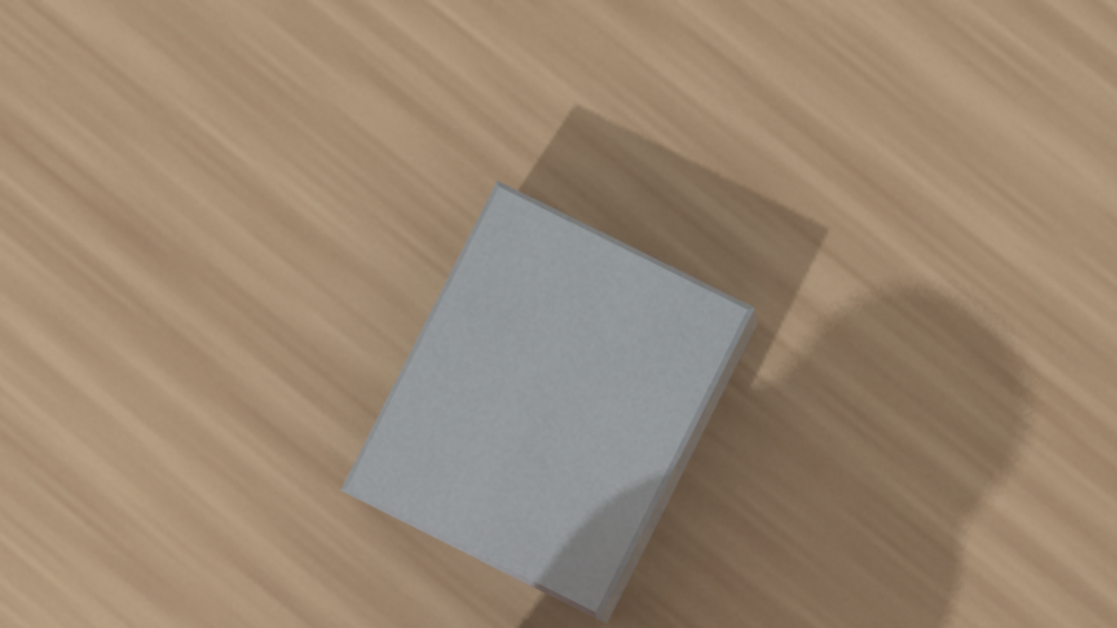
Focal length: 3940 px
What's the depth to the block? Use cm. 54.6 centimetres.
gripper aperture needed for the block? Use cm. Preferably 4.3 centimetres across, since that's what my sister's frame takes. My estimate is 4.1 centimetres.
